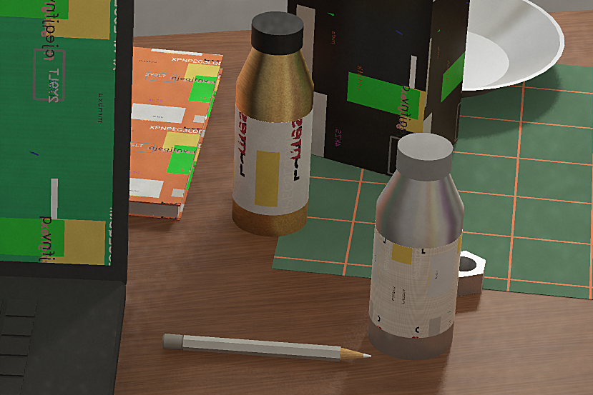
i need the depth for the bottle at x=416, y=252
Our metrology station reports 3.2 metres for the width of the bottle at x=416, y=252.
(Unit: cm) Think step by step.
3.2 metres can't be right, so I'll go by the picture.
Real size ~ 4.8 cm
Edge pixels: (373, 243), (460, 249)
Apparent size = sqrt((460 - 373)**2 + (249 - 243)**2) = 87 px
Focal length ~ 2480 px
Distance = focal length * real size / apparent size = 2480 * 4.8 / 87 = 136.8 cm
